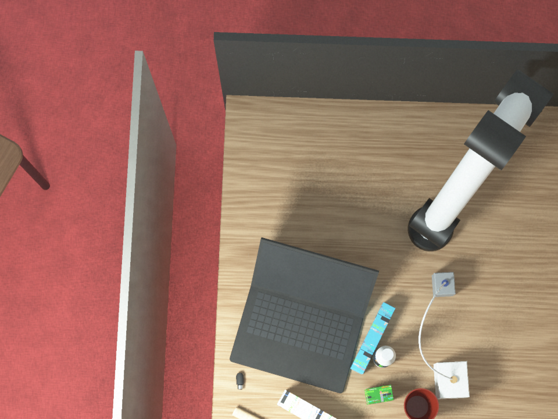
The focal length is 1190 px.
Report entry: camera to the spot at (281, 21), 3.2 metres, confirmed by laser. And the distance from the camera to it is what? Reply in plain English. That's given as 3.2 metres.
